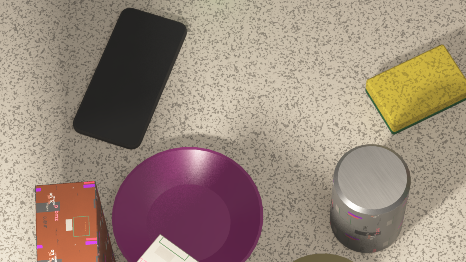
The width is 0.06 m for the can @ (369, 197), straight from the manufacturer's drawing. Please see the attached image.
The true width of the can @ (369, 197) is 0.06 m.
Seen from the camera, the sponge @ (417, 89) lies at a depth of 1.36 m.
